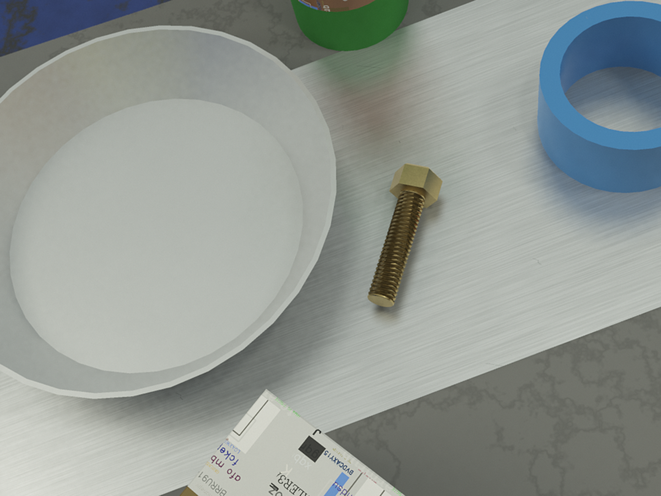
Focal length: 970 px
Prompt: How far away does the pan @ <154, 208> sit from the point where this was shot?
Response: 23.5 inches

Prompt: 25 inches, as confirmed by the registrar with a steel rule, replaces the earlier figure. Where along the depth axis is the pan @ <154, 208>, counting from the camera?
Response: 25 inches

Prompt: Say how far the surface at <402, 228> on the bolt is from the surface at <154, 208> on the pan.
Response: 6.6 inches

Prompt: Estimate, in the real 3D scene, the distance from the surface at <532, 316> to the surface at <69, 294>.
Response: 11.4 inches

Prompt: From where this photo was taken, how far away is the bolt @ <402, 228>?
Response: 22.9 inches

